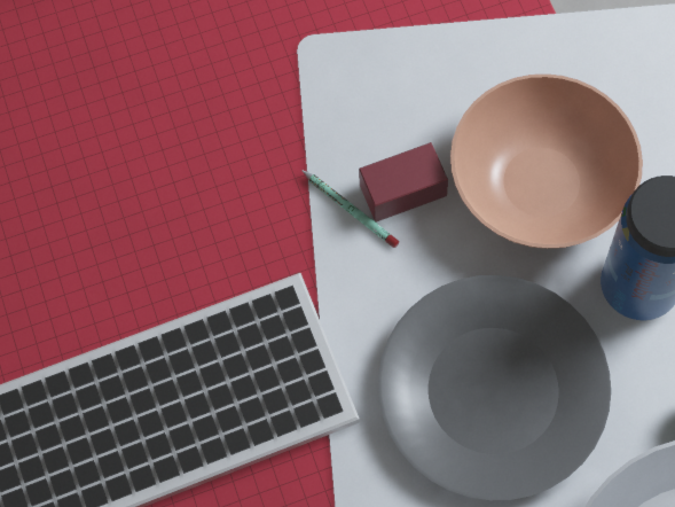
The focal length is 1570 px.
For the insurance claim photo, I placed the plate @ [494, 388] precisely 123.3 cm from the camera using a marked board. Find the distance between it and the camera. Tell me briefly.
123.3 cm from the camera.

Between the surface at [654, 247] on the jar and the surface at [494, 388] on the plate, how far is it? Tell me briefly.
19.1 cm

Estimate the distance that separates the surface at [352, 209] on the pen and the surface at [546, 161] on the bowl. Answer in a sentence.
It comes to 16.7 cm.

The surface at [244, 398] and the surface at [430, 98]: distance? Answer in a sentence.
It comes to 30.7 cm.

